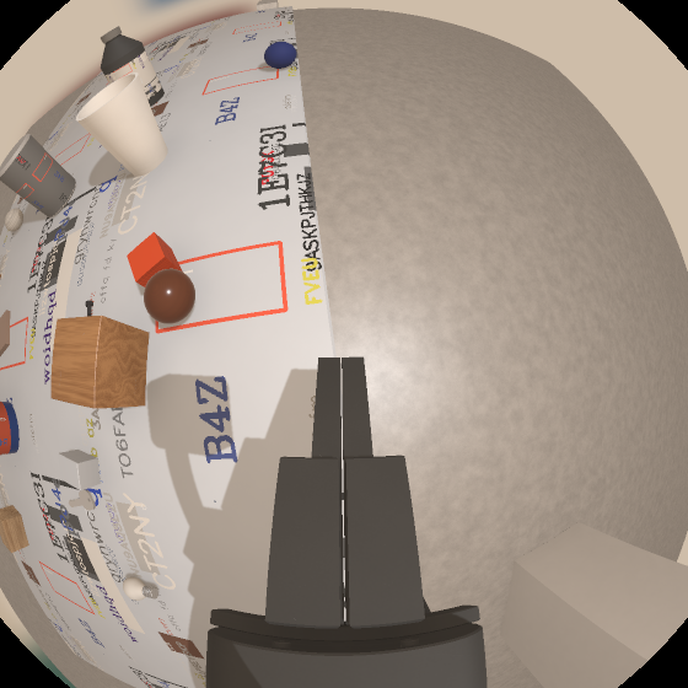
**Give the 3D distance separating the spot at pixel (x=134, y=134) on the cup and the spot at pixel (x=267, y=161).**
14.4 centimetres

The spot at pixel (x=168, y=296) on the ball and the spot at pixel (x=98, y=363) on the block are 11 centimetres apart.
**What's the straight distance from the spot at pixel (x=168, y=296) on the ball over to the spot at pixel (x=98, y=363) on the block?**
11 centimetres

